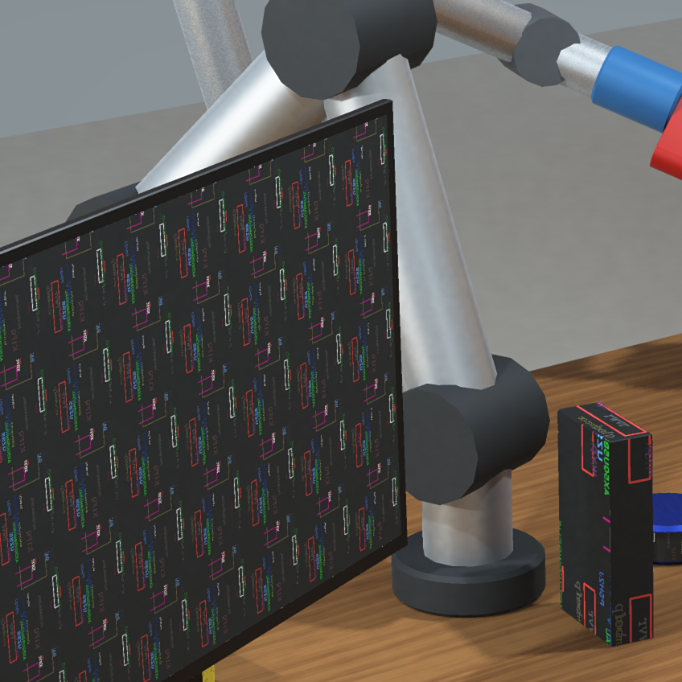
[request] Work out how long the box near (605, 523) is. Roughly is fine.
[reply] Looks like 0.2 m.
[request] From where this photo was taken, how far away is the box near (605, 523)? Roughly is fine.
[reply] Roughly 2.3 m.
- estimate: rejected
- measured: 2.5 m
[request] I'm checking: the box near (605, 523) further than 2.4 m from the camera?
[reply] Yes.
